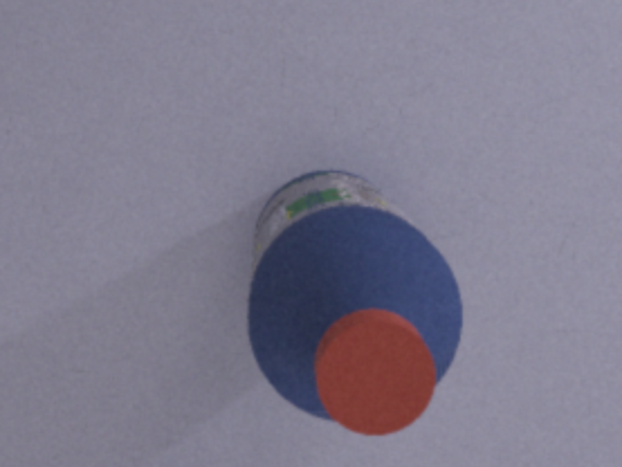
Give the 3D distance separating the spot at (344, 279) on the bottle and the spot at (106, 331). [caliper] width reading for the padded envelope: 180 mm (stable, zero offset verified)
About 201 mm.
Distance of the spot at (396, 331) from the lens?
About 250 mm.
